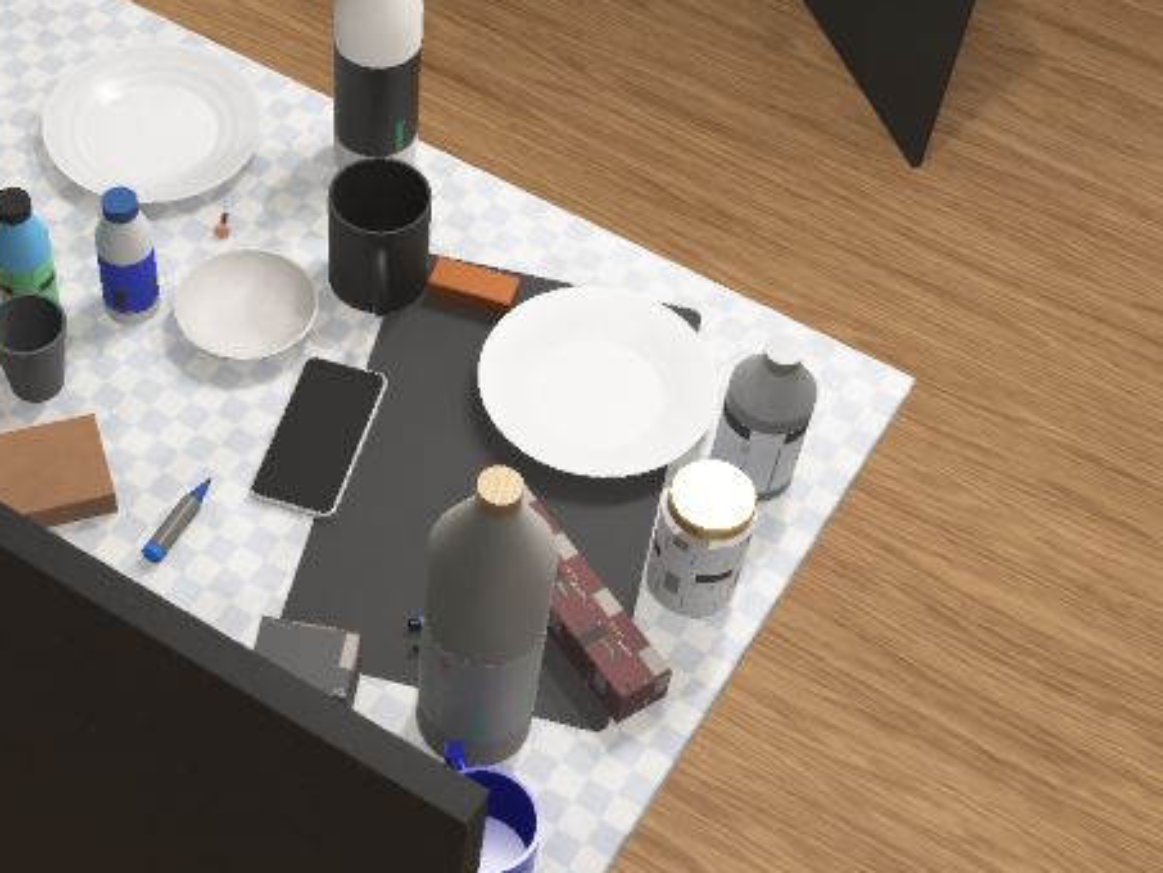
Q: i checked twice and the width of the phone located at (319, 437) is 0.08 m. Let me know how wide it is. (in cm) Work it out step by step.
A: Real size ≈ 8.0 cm (given)
Answer: 8.0 cm
